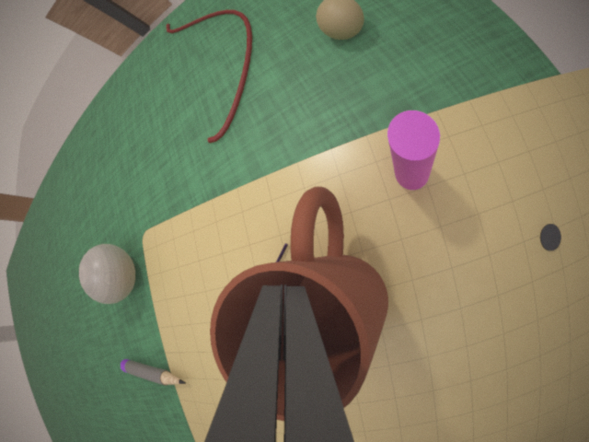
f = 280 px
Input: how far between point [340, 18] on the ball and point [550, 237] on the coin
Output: 219 mm
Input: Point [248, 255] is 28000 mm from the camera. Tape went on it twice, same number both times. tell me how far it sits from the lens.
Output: I think there's been a mix-up: it looks like 223 mm, not 28000 mm.
